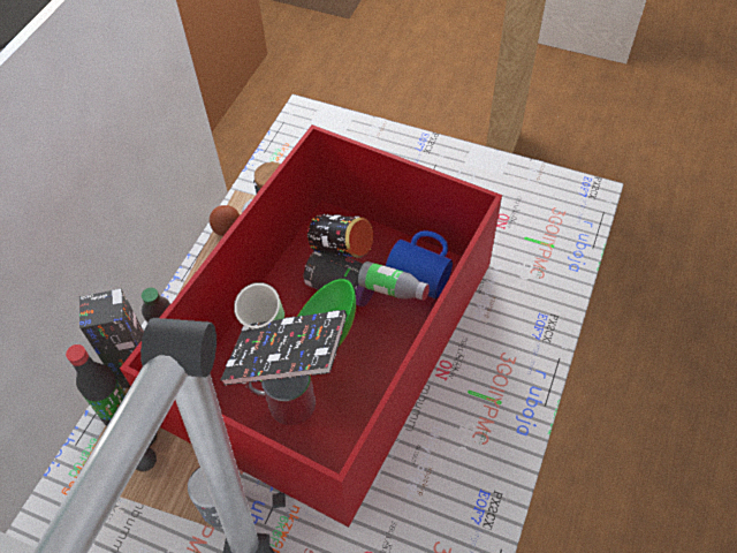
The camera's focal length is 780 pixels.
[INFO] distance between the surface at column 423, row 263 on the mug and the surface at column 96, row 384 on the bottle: 63cm
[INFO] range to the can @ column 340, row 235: 142cm
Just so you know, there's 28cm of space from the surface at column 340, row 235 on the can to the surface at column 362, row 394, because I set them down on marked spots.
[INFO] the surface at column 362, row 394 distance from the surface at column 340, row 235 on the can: 28cm
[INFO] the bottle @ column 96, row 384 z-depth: 122cm
